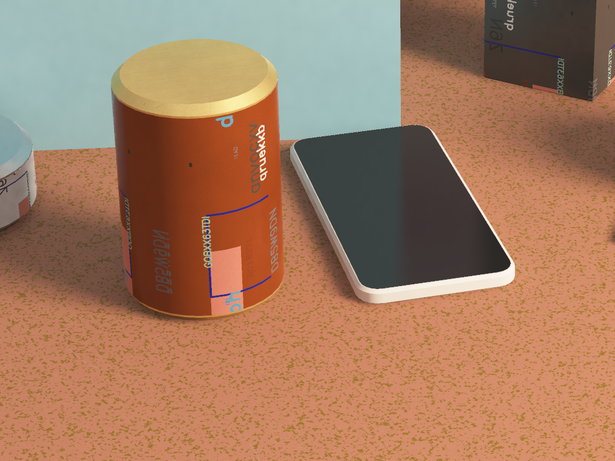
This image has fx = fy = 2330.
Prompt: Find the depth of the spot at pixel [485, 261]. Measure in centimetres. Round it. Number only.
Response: 108

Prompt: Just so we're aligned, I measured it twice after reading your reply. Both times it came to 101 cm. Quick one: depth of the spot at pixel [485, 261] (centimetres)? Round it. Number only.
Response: 101

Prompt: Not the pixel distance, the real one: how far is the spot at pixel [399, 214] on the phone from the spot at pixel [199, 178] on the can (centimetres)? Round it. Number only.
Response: 13

